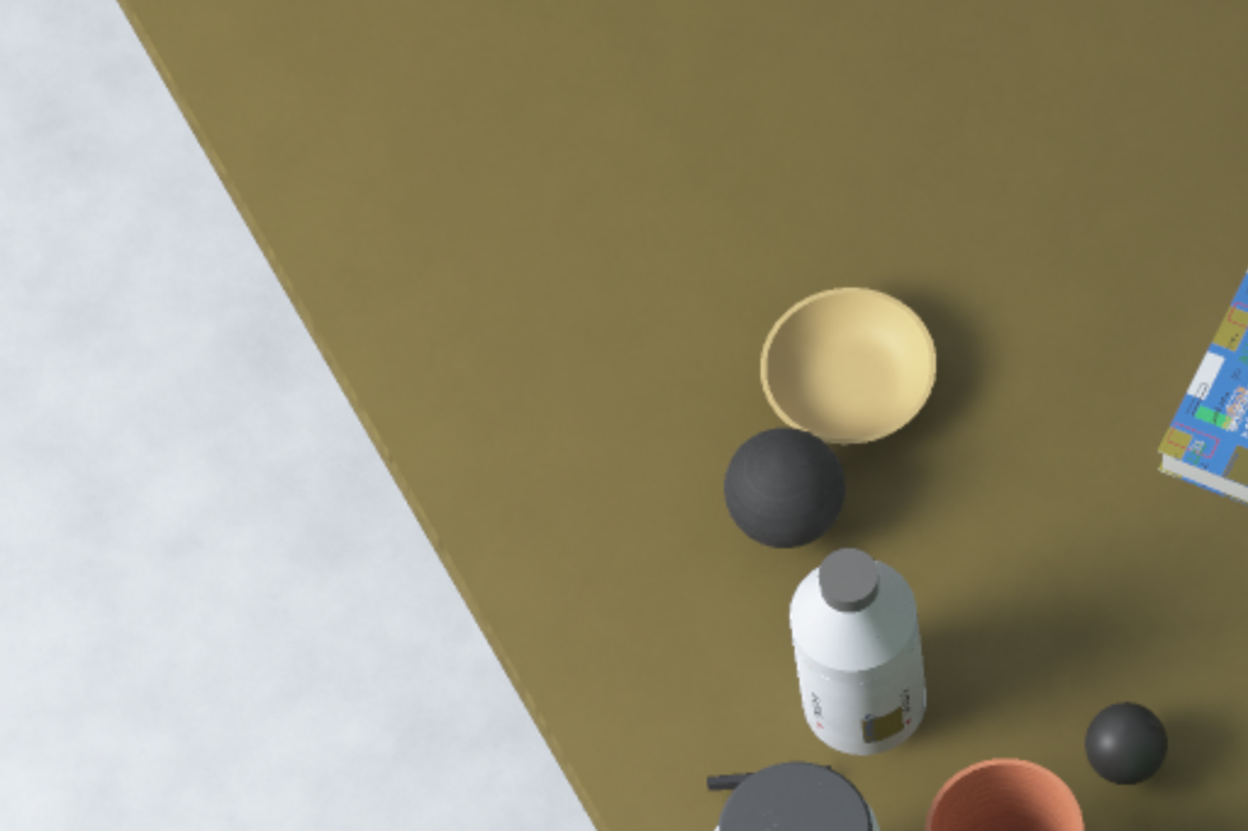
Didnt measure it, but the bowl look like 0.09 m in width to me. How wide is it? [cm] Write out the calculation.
Depth ≈ 389.7 cm
Opposite edges: (761, 365), (934, 365)
Span in pixels = 934 − 761 = 173 px
Focal length ≈ 7350 px
Real span = depth × span in pixels ÷ focal length = 389.7 × 173 ÷ 7350 = 9.2 cm
